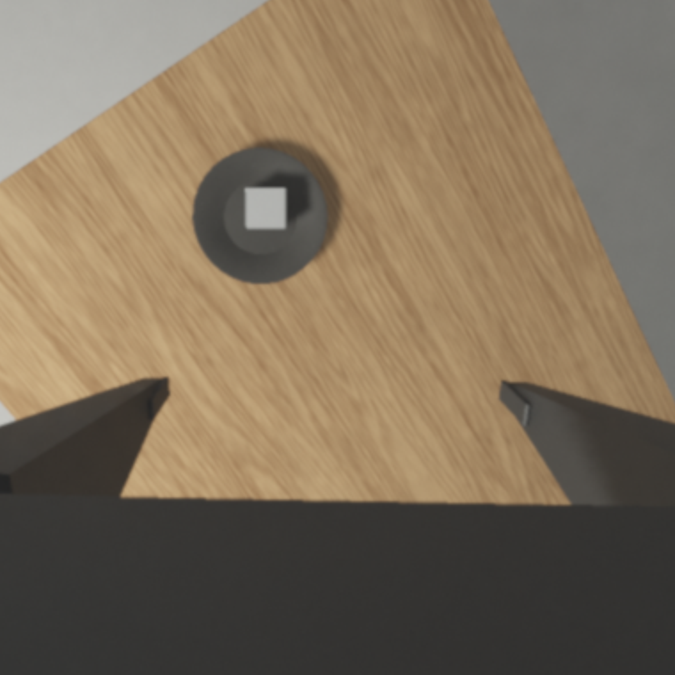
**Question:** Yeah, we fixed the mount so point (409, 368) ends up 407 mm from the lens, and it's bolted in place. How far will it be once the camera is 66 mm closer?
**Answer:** Going by the figure you gave, it's 341 mm.

